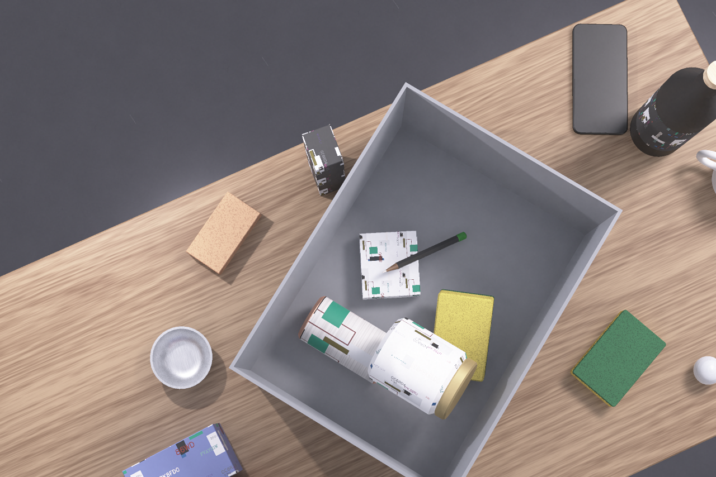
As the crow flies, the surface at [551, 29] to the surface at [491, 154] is 1.03 m.
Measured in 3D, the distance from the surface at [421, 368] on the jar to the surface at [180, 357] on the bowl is 0.35 m.
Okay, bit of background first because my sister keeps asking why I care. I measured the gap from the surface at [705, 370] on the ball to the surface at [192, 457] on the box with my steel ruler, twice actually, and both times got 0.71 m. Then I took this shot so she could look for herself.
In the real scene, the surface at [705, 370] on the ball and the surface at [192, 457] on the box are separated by 0.71 m, point to point.
